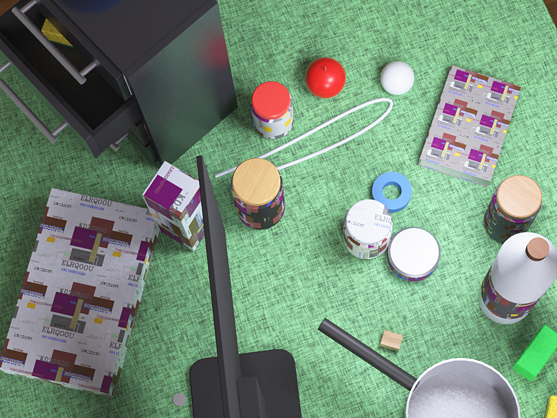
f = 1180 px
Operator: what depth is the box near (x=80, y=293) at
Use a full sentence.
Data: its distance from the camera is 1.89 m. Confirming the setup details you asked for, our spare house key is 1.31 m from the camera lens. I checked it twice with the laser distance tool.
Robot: The camera is separated from the box near (x=80, y=293) by 1.89 m.
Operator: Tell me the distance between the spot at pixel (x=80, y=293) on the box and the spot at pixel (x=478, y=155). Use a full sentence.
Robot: The vector from the spot at pixel (x=80, y=293) on the box to the spot at pixel (x=478, y=155) has a length of 0.68 m.
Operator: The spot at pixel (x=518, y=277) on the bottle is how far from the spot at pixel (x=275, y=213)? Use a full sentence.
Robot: From the spot at pixel (x=518, y=277) on the bottle to the spot at pixel (x=275, y=213) it is 0.43 m.
